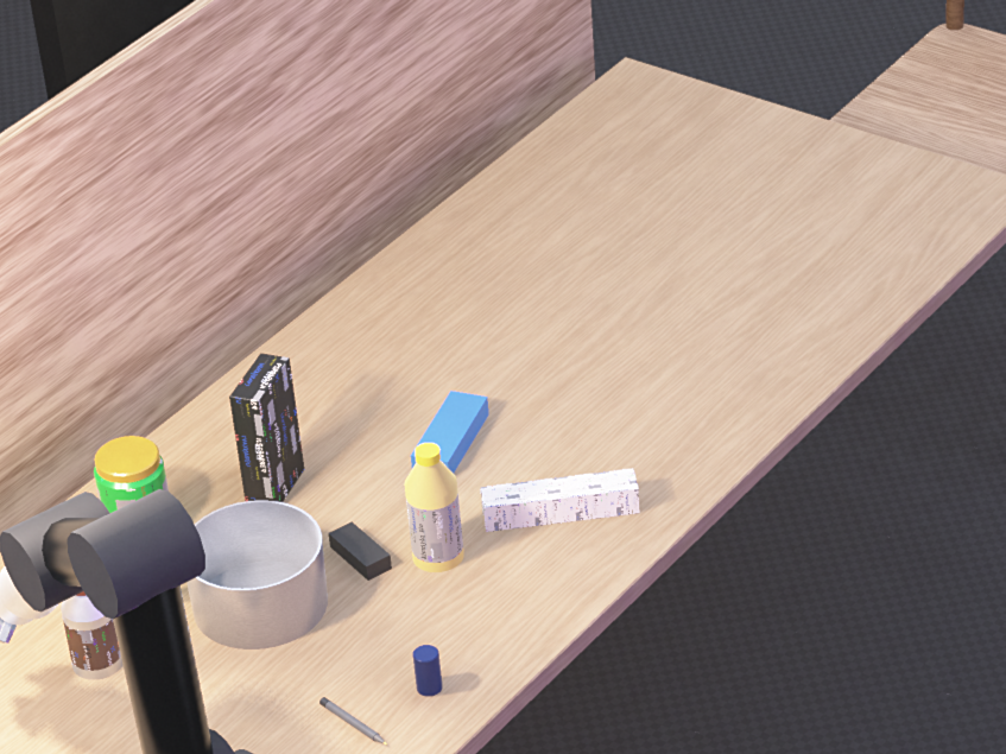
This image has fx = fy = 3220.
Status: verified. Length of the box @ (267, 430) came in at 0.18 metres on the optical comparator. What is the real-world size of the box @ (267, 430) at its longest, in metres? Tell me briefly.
It's 0.18 metres long.
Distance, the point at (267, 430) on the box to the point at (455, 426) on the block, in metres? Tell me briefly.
Straight line: 0.26 metres.
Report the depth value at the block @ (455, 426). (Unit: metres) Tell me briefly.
4.06 metres from the camera.
